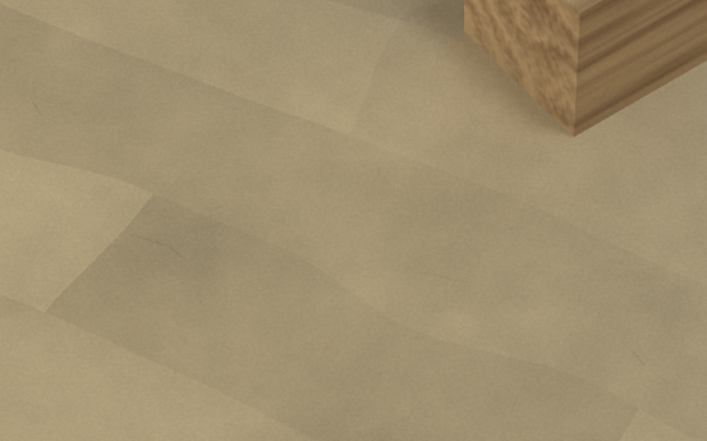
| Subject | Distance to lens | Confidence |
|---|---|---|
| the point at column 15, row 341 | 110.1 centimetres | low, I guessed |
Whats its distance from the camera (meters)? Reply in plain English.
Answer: The depth is 0.938 m.
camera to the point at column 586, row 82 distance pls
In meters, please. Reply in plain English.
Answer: About 0.967 m from the camera.
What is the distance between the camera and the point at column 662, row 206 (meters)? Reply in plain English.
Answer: The depth is 0.965 m.
